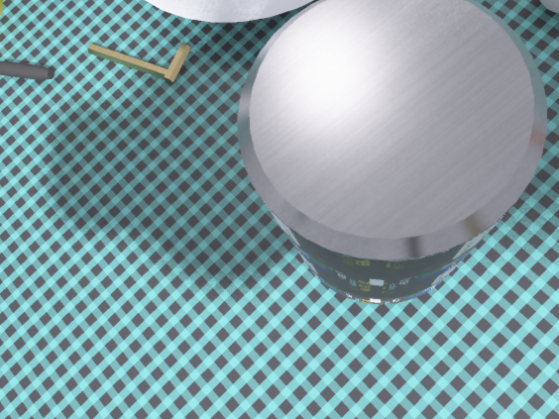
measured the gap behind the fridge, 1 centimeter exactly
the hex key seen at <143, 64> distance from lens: 26 centimeters
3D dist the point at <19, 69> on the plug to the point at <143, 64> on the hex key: 7 centimeters
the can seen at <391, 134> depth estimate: 12 centimeters
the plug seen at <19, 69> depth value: 27 centimeters
